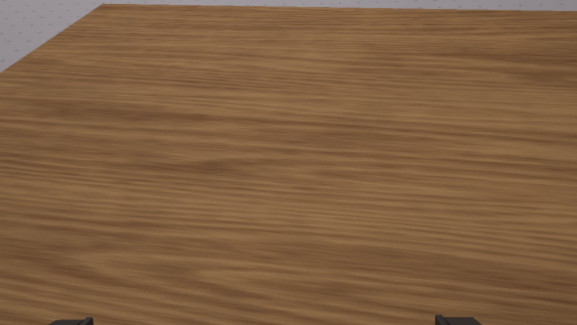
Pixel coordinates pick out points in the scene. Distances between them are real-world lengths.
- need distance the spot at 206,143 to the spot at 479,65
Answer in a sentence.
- Measured point to point, the spot at 206,143 and the spot at 479,65 are 6.4 inches apart.
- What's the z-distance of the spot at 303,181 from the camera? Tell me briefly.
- The spot at 303,181 sits 6 inches from the camera.
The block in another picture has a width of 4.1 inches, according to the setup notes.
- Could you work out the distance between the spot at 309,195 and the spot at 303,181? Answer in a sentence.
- A string stretched from the spot at 309,195 to the spot at 303,181 would measure 0.3 inches.
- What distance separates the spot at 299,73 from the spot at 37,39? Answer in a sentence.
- The spot at 299,73 and the spot at 37,39 are 8 inches apart.
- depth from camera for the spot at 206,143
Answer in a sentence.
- The spot at 206,143 has a depth from the camera of 6.9 inches.
